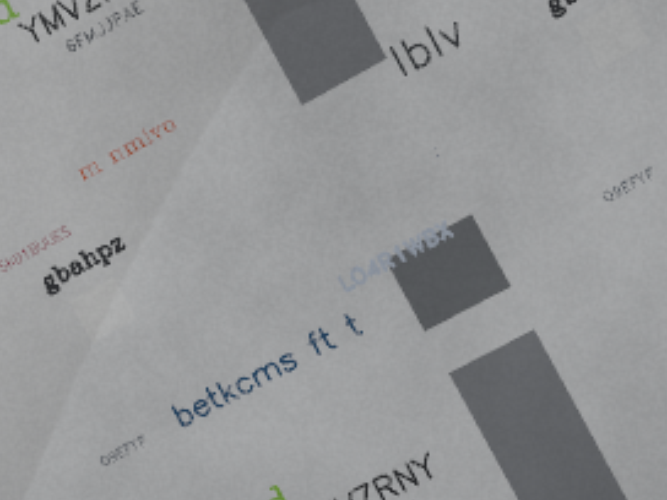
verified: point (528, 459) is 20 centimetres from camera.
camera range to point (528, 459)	20 centimetres
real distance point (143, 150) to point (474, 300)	6.3 centimetres
